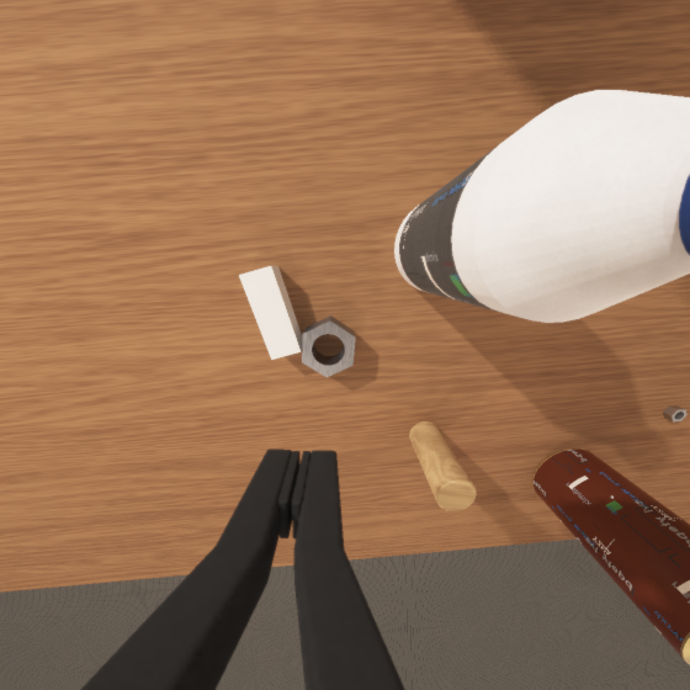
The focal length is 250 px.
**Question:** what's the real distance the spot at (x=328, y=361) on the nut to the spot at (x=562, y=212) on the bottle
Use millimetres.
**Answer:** 157

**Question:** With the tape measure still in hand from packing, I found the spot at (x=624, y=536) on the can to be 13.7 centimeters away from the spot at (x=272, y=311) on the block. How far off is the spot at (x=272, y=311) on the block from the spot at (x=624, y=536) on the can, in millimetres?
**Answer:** 137

